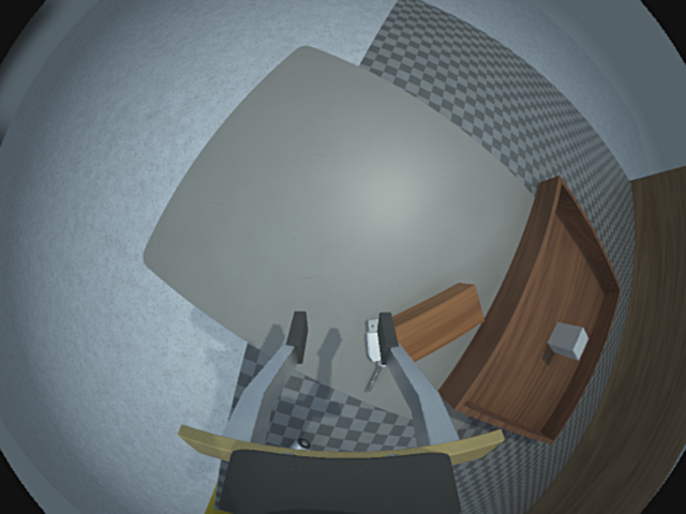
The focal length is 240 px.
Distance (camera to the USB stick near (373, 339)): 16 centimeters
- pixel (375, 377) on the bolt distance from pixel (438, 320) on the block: 6 centimeters.
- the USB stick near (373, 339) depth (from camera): 16 centimeters.
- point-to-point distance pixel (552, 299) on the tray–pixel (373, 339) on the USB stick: 20 centimeters.
